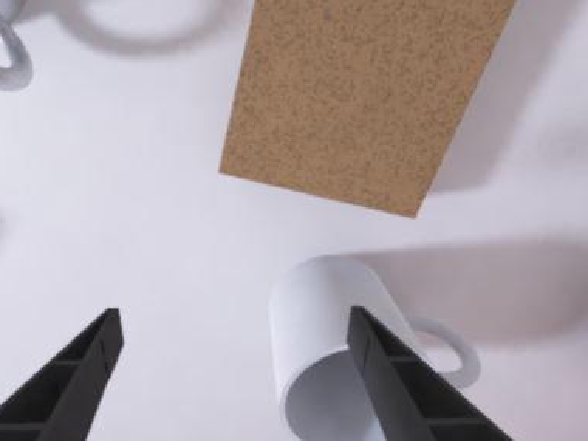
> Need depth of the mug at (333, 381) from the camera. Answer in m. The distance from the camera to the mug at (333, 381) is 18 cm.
0.18
